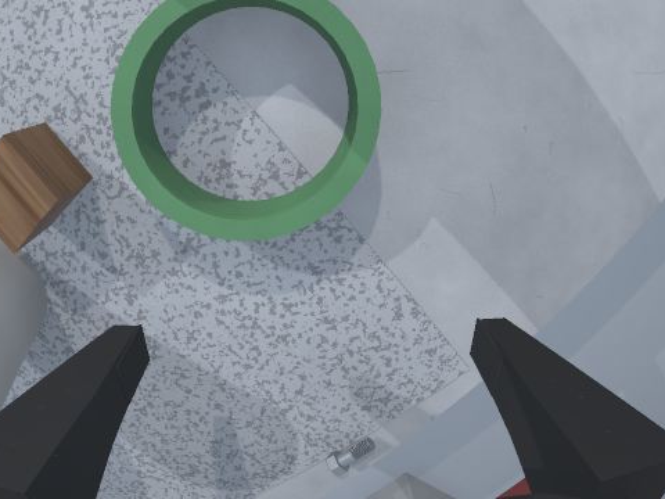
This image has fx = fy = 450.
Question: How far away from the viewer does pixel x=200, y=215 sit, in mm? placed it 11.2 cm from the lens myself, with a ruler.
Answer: 112 millimeters

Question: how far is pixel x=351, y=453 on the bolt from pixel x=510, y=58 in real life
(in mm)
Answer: About 156 millimeters

